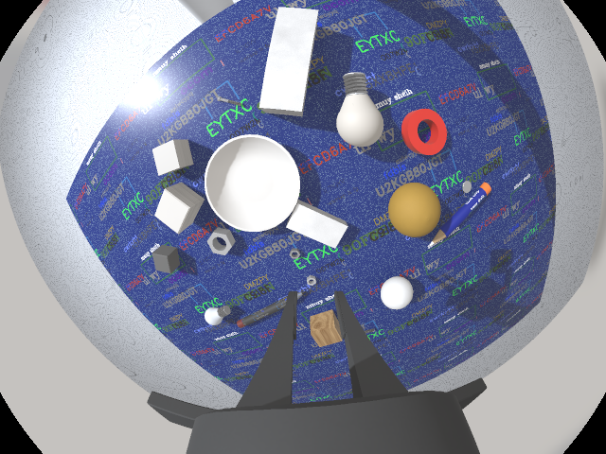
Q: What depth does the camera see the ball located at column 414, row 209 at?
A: 20.8 cm
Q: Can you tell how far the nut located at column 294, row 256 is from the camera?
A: 29.4 cm
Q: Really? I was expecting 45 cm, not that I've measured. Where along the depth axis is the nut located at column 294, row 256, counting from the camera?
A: 29.4 cm
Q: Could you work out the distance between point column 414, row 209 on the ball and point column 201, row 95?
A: 29.1 cm
